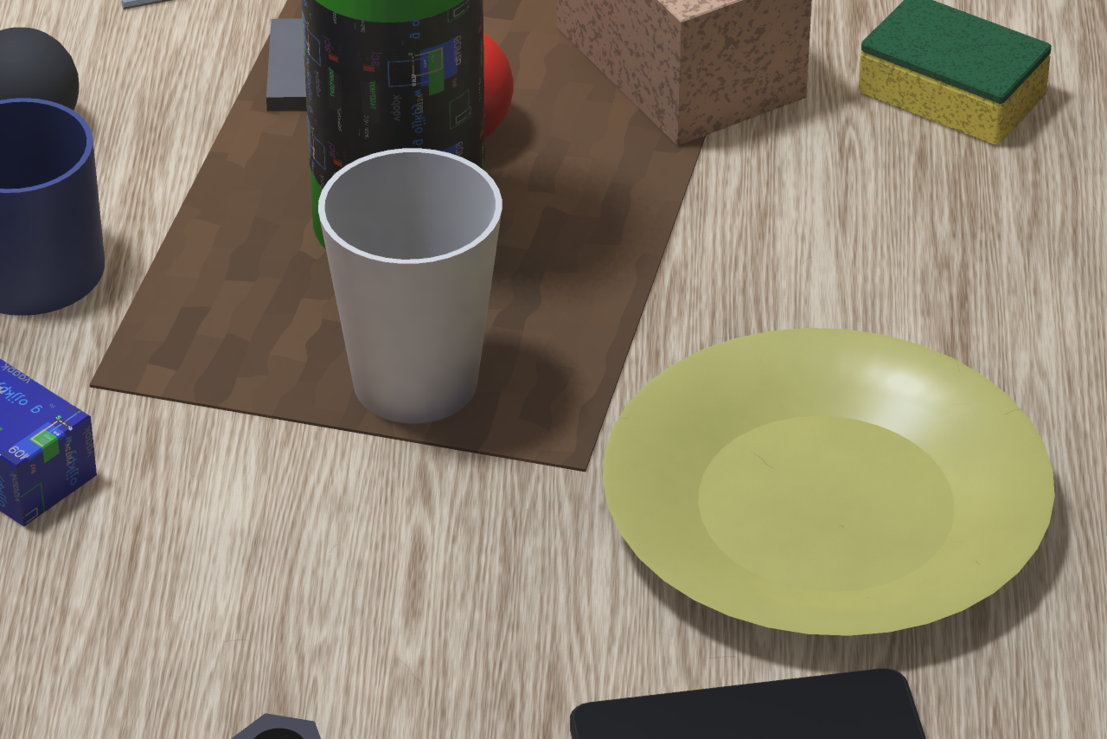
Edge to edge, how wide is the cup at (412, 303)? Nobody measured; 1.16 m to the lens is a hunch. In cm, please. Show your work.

Distance from the camera ≈ 178.4 cm
Edges: (337, 300), (493, 269)
Size in the image = √((493 − 337)² + (300 − 269)²) = 159 px
Focal length ≈ 3830 px
True size = distance from the camera × size in the image ÷ focal length = 178.4 × 159 ÷ 3830 = 7.4 cm
